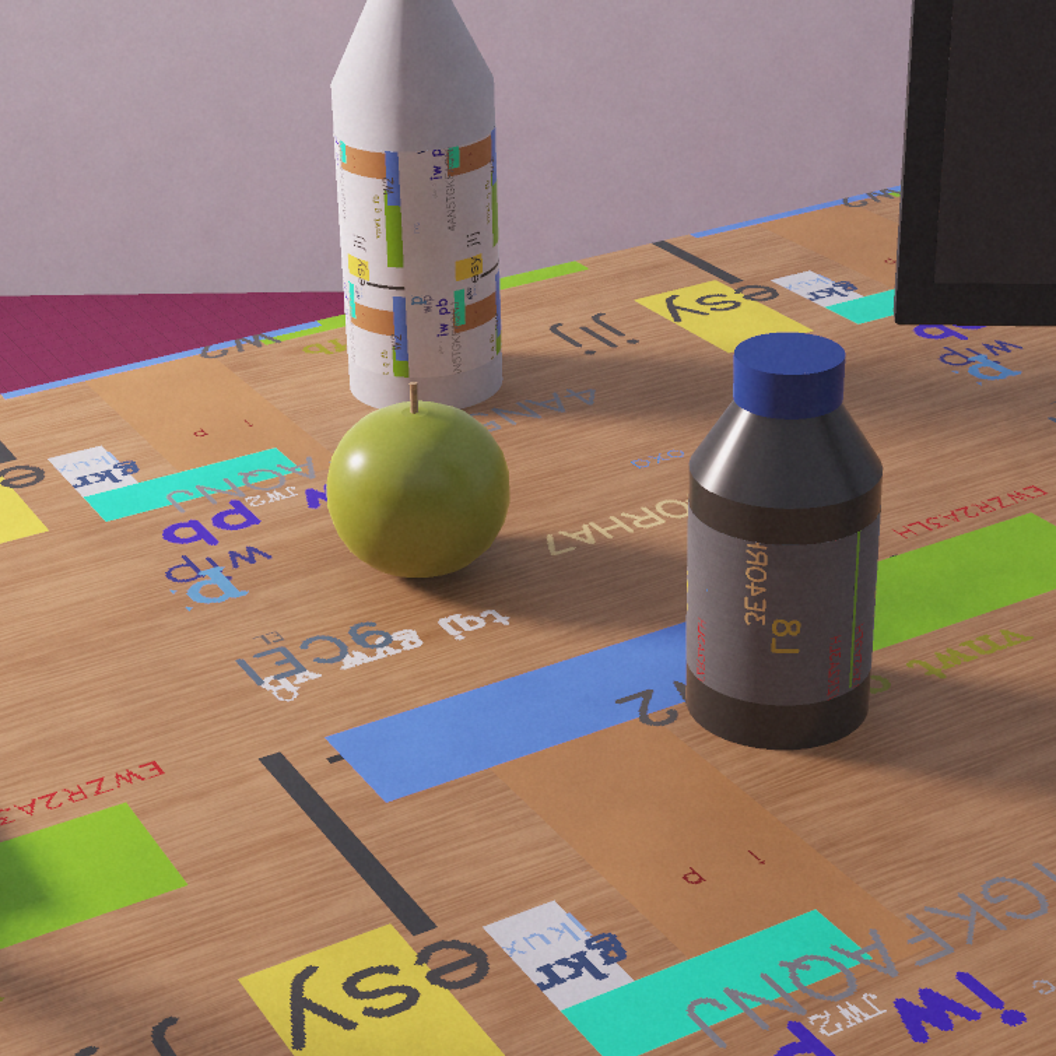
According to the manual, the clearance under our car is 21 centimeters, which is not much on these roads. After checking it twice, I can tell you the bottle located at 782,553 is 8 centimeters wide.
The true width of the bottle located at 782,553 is 8 centimeters.
